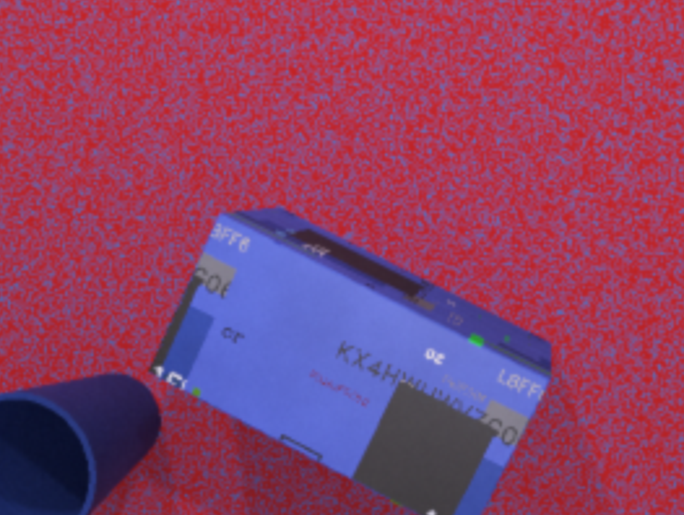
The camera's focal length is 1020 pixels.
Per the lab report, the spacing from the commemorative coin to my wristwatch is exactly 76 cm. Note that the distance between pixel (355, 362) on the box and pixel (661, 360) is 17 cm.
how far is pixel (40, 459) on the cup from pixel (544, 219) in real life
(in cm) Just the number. 28.6
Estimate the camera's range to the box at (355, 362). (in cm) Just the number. 43.5
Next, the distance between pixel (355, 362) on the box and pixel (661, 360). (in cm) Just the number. 17
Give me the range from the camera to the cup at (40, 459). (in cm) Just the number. 53.3
